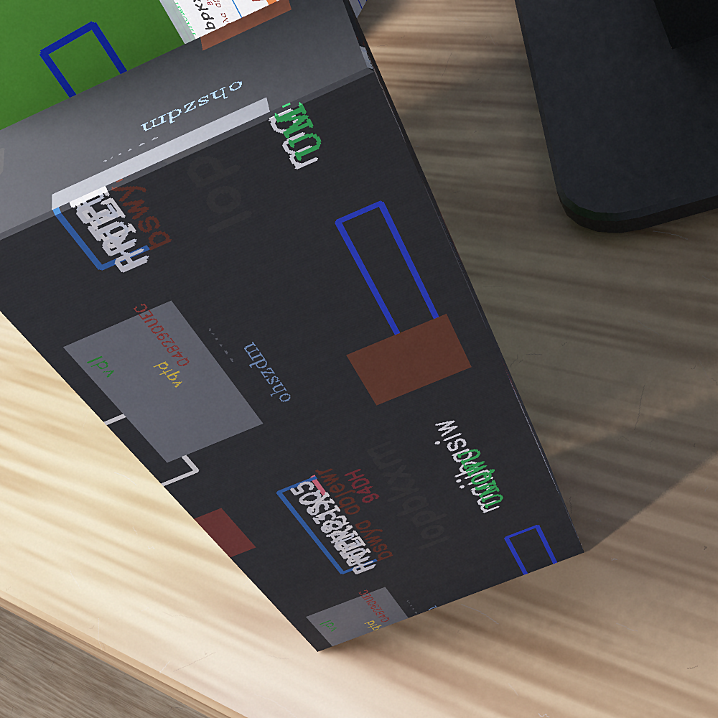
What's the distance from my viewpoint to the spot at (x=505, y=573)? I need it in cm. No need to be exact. 31
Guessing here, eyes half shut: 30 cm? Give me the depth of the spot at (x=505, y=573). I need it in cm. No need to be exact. 31
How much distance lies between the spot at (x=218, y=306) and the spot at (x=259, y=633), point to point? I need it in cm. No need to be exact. 15
